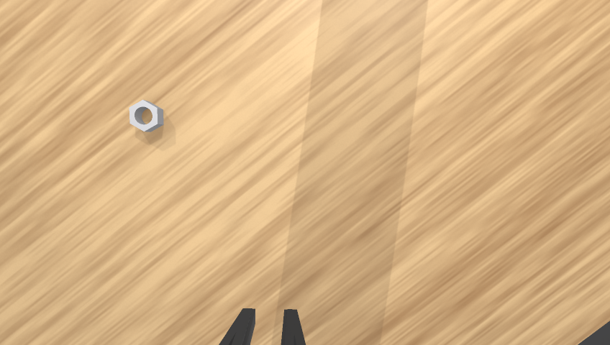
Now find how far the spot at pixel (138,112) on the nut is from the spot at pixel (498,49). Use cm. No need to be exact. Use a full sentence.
Measured point to point, the spot at pixel (138,112) on the nut and the spot at pixel (498,49) are 23 cm apart.
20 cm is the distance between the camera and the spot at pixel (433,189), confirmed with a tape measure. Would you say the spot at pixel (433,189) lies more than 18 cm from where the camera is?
Yes.
